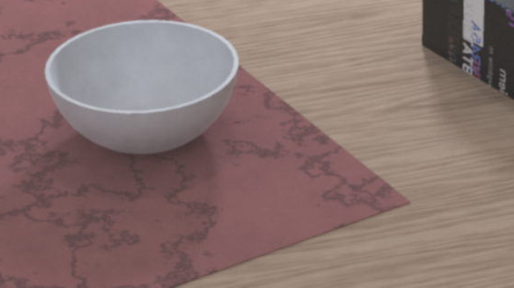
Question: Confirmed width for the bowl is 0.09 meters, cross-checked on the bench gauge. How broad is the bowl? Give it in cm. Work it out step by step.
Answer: Physical size = 9.0 cm (your figure)
Answer: 9.0 cm
